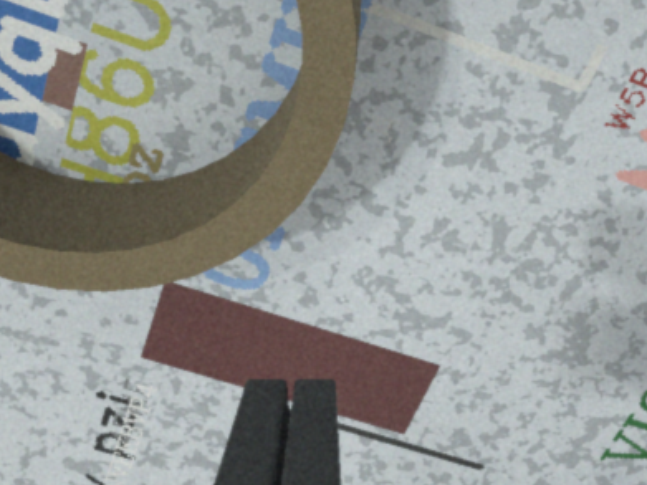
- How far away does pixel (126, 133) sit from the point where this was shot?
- 7.8 in
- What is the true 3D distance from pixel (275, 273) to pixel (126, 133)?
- 1.6 in
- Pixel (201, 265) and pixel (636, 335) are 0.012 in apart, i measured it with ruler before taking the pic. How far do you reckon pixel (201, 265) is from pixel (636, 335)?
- 0.012 in can't be right. It looks like about 3.6 in.
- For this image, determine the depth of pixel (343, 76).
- 6.5 in
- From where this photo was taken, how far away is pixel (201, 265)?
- 7.3 in
